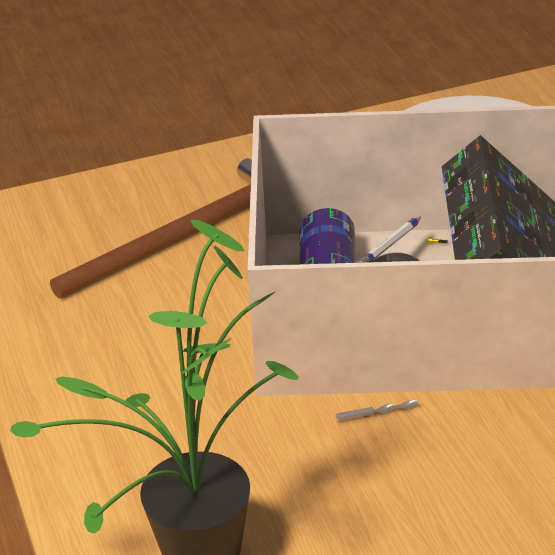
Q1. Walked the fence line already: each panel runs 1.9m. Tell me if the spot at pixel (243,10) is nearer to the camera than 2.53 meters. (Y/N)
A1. N

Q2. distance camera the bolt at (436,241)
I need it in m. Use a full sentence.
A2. The bolt at (436,241) sits 1.83 meters from the camera.

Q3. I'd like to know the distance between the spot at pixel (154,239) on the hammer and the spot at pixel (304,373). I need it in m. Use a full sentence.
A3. The distance from the spot at pixel (154,239) on the hammer to the spot at pixel (304,373) is 0.32 meters.

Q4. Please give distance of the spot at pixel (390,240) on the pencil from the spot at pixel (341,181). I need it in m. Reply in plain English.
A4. Straight-line distance, the spot at pixel (390,240) on the pencil to the spot at pixel (341,181): 0.11 meters.

